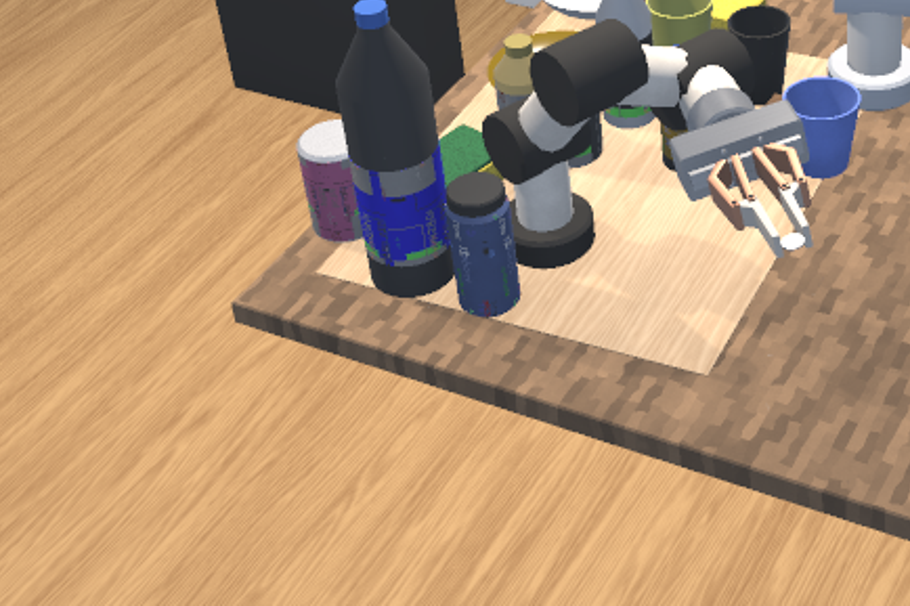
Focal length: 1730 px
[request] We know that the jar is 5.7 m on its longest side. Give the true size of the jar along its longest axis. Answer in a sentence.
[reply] Roughly 0.14 m. The 5.7 m figure must have the wrong number or unit.
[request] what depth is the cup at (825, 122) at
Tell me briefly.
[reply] About 1.78 m.
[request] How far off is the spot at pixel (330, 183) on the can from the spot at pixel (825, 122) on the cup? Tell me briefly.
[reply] Somewhere around 0.51 m.
